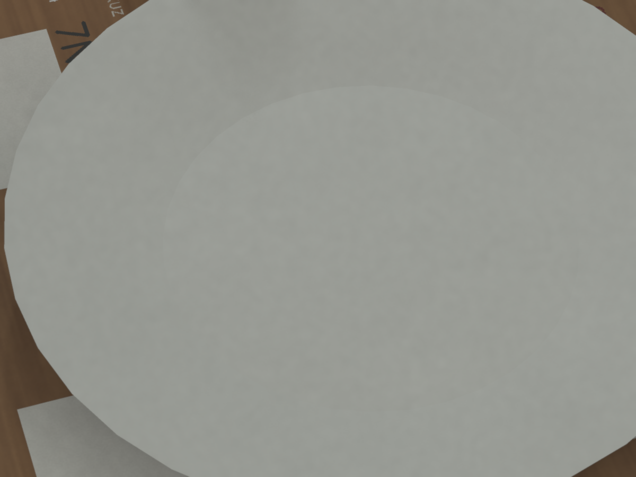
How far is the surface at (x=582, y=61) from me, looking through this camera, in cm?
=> 89.5
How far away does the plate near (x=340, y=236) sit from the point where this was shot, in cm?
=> 85.9
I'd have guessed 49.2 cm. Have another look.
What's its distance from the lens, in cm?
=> 85.9
